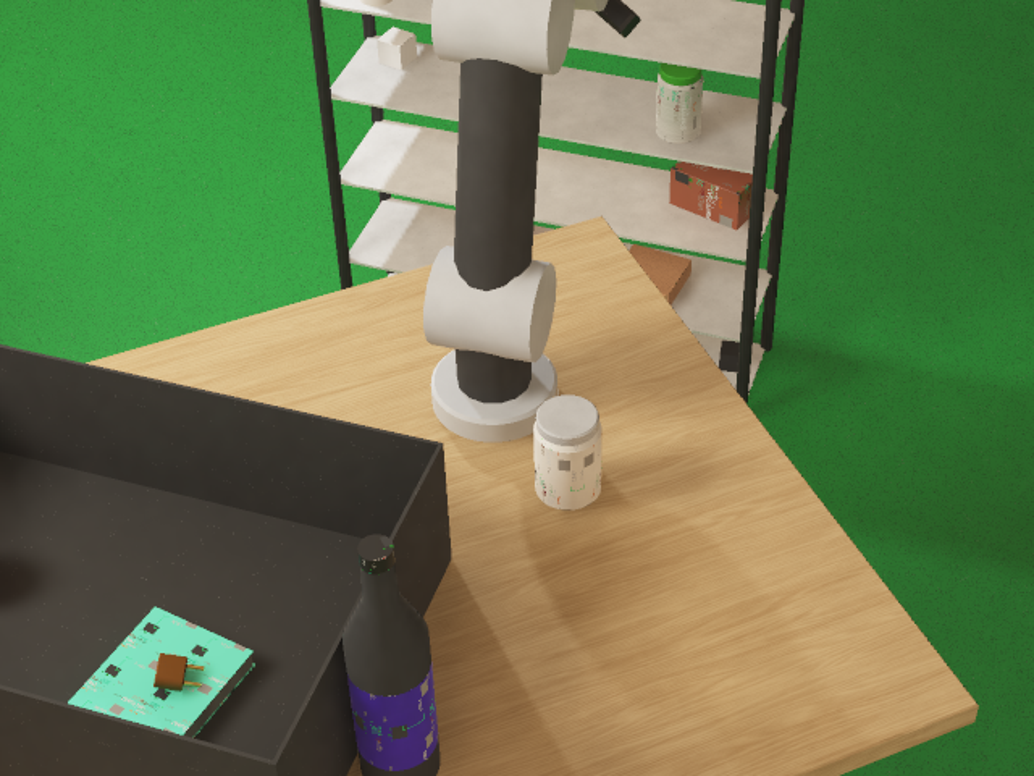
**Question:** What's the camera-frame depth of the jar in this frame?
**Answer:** Roughly 1.87m from the viewpoint.

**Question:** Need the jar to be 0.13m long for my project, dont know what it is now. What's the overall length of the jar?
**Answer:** Around 0.12m long.

